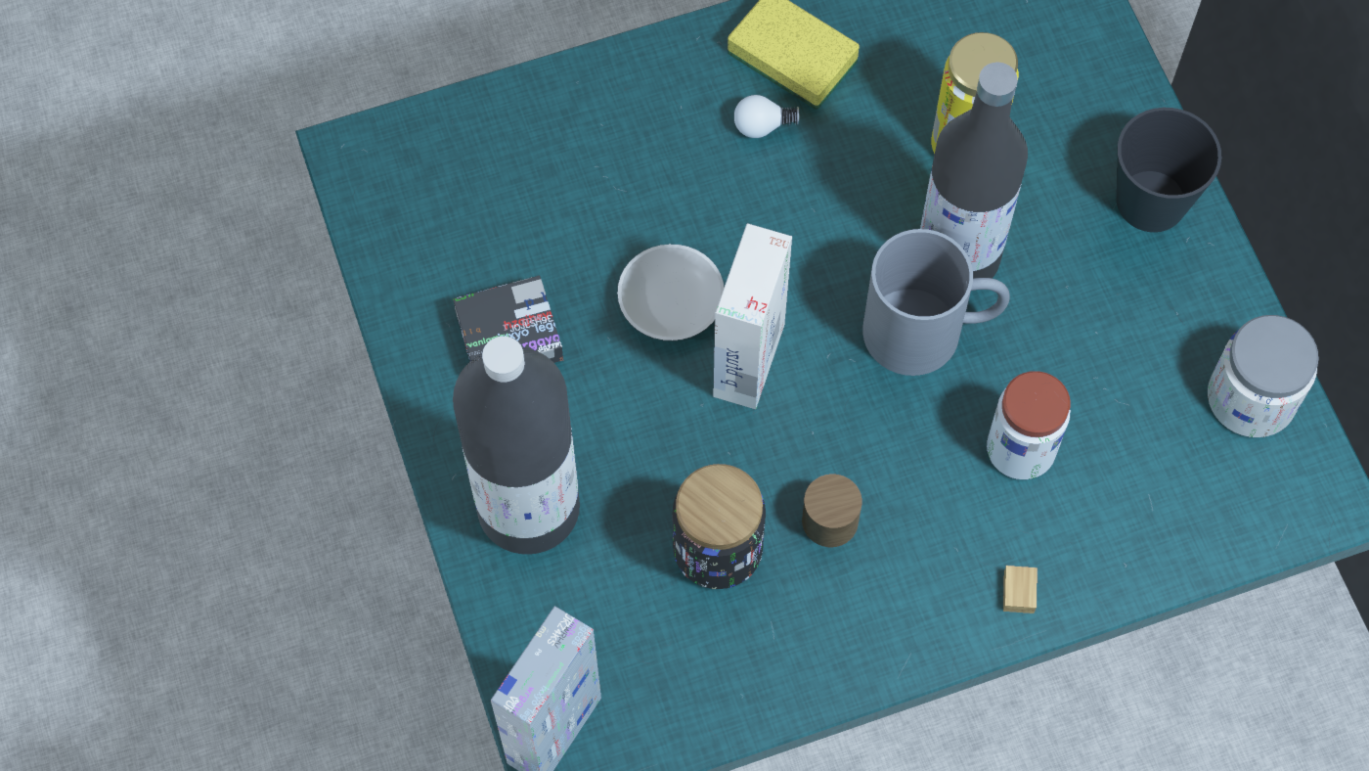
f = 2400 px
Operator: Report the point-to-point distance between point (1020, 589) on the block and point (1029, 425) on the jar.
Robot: It's about 0.14 m.
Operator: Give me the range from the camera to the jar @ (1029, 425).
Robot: I'd say 1.97 m.
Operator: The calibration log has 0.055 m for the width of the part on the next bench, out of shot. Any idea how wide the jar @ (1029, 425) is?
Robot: Something like 0.06 m.
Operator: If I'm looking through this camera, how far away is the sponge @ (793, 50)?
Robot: Roughly 2.21 m.
